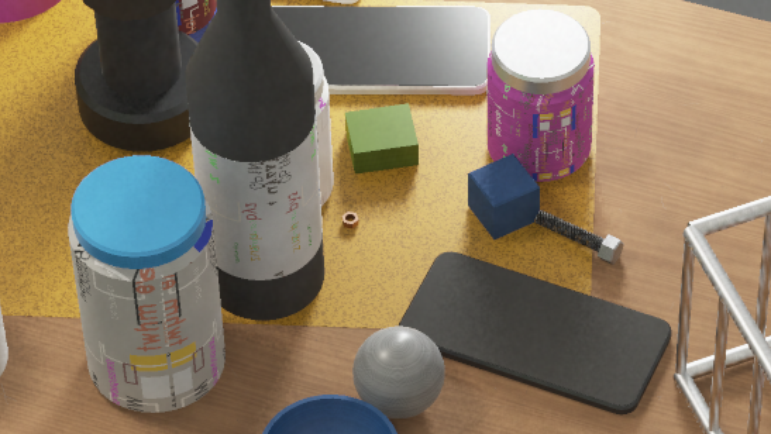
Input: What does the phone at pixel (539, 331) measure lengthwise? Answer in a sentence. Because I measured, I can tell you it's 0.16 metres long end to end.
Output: It's 0.16 metres long.
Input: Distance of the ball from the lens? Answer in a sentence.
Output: The depth is 2.12 metres.
